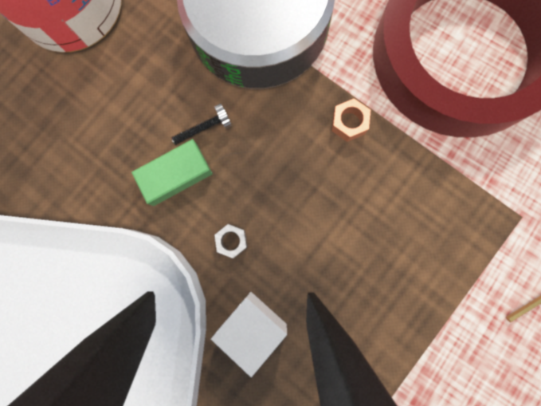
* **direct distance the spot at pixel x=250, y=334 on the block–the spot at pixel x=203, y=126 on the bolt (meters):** 0.11
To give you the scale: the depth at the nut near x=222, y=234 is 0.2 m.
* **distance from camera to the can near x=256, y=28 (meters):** 0.19
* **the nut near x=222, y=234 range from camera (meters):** 0.2
